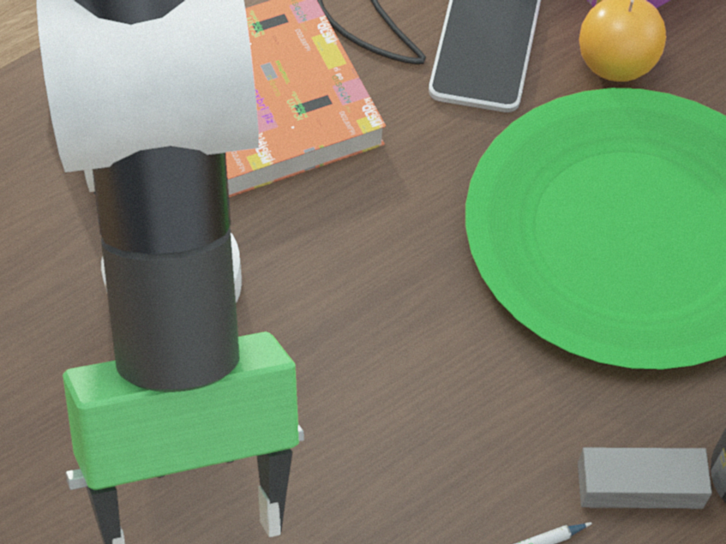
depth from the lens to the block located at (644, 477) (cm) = 94.5
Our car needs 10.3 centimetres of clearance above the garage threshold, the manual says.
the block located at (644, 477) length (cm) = 8.5
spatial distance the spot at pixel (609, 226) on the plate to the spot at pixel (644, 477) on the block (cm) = 21.6
